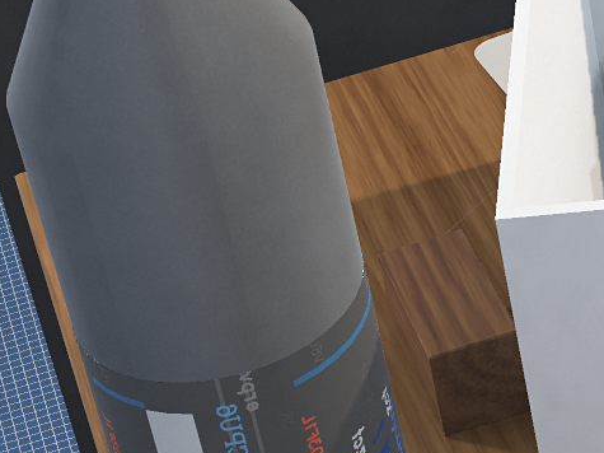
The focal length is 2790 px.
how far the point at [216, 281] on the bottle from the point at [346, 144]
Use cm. 40 cm
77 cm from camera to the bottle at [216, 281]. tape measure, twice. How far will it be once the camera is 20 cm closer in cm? 57 cm
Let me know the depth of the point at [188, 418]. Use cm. 79.8 cm
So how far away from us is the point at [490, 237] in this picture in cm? 109.1 cm
